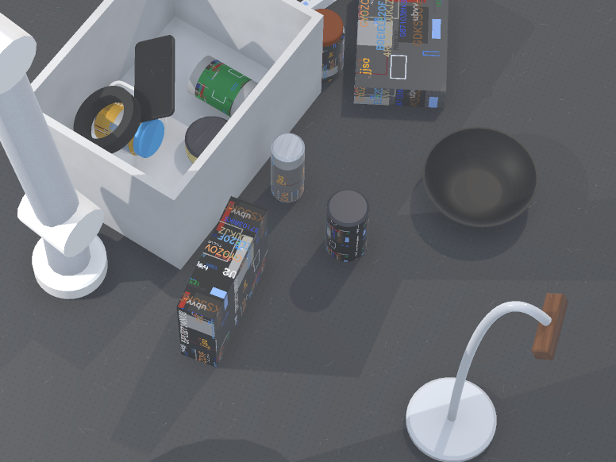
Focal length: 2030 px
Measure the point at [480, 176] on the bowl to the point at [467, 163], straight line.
about 0.03 m
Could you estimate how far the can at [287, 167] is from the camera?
about 3.15 m
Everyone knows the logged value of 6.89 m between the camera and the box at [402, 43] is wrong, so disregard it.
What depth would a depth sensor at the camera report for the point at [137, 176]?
about 3.01 m
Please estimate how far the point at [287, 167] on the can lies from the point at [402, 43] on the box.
about 0.34 m
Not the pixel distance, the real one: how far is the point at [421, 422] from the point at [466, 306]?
about 0.22 m
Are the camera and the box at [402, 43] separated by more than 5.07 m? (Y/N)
N
